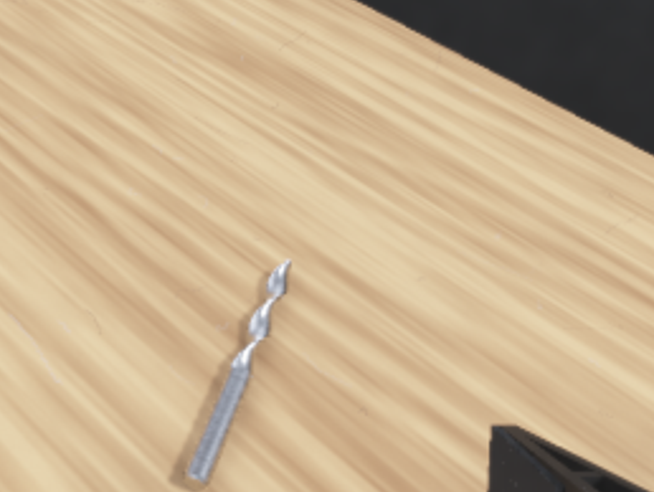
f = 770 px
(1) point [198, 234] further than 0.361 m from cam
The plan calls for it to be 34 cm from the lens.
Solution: no
